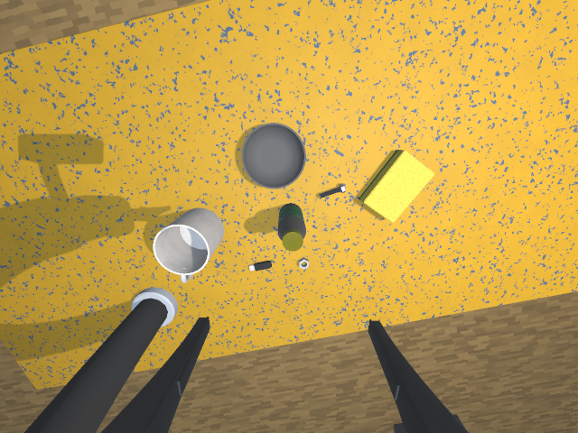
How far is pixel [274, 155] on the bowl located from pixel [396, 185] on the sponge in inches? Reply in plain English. That's roughly 8.8 in.
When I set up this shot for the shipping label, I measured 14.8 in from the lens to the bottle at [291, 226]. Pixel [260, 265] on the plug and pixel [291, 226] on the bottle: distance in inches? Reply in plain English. It comes to 7.1 in.
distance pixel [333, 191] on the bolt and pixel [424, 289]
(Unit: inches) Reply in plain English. I get 12.6 in.
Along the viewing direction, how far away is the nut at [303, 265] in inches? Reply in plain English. The camera is 20.7 in from the nut at [303, 265].
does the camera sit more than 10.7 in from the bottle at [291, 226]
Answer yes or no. yes
